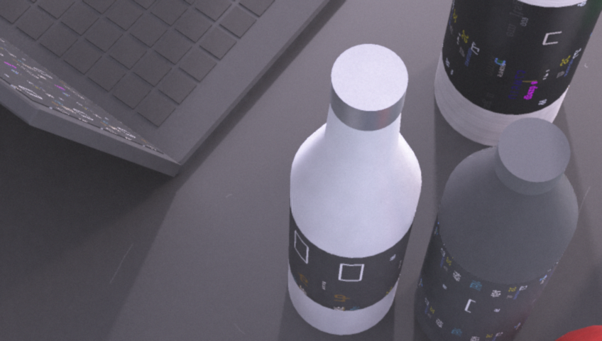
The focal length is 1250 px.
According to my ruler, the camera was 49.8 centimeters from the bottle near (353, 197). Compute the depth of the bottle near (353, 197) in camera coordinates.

49.8 centimeters.

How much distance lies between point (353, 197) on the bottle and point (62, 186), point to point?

22.1 centimeters

